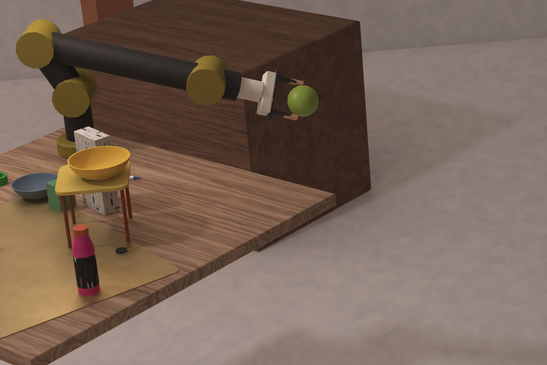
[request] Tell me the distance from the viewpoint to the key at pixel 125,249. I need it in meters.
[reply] 3.4 m
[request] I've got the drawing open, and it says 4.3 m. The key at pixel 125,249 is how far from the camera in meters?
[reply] 4.3 m
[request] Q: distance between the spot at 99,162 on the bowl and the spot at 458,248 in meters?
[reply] 2.31 m
